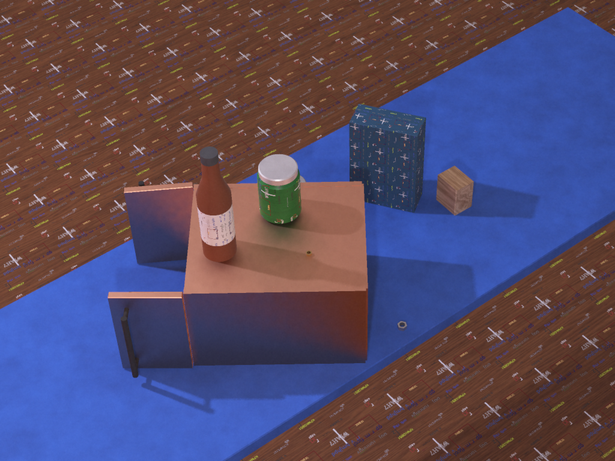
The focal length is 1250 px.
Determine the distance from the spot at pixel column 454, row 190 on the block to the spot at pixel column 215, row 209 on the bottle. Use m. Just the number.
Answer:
0.6
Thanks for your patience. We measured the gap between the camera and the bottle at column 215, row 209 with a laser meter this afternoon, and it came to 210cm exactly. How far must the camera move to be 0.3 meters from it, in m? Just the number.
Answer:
1.8
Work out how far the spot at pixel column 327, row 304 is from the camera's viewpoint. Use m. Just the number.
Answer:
2.16
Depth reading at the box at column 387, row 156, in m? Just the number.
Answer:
2.46
